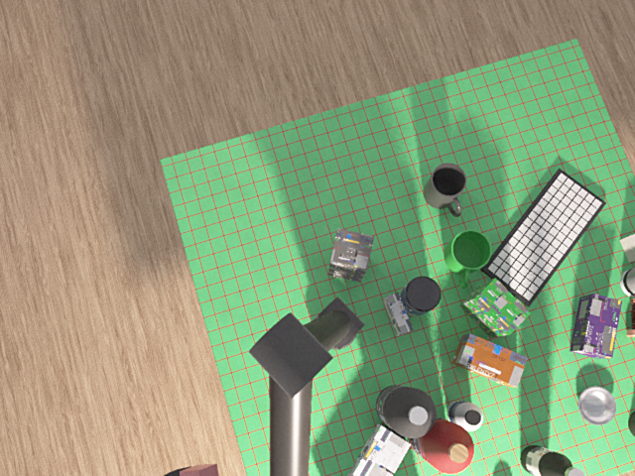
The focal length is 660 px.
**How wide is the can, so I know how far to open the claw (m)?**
Close to 0.08m.

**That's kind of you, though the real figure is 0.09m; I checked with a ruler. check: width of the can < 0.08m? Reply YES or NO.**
NO

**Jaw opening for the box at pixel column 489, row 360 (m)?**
0.08m

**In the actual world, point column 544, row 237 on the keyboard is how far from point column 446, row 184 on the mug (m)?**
0.27m

